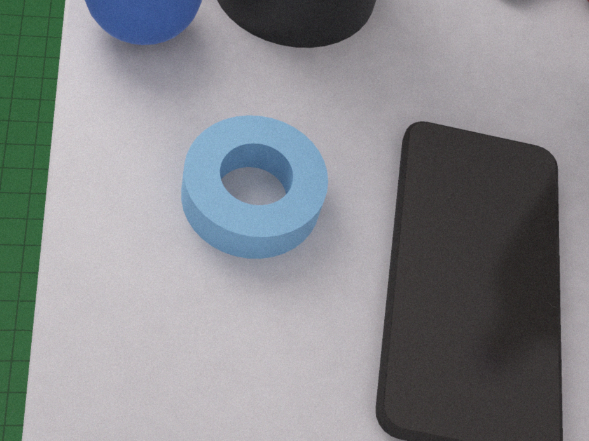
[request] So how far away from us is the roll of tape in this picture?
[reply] 403 millimetres.
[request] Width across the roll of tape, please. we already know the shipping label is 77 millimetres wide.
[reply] 62 millimetres.
